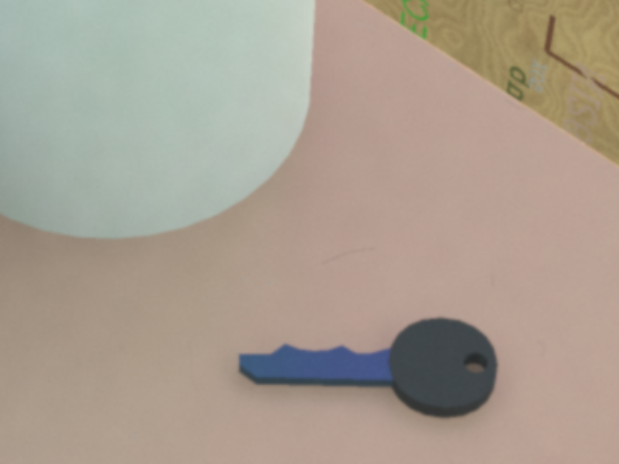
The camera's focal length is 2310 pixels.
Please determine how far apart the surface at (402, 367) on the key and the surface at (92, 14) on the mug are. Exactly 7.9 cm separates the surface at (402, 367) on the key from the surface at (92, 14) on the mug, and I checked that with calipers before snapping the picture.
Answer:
7.9 cm
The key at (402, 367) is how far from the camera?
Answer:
About 38.3 cm
